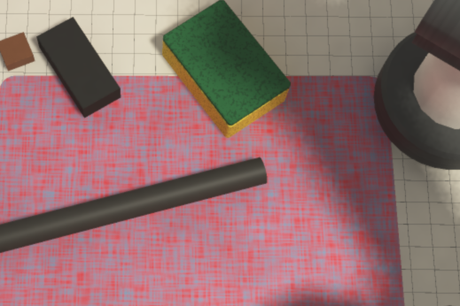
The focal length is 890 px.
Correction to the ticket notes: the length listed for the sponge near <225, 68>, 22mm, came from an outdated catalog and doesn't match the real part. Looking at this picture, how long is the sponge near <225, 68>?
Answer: 111mm.
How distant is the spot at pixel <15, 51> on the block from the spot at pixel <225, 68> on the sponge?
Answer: 198mm.
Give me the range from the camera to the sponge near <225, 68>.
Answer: 801mm.
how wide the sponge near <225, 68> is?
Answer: 74mm.
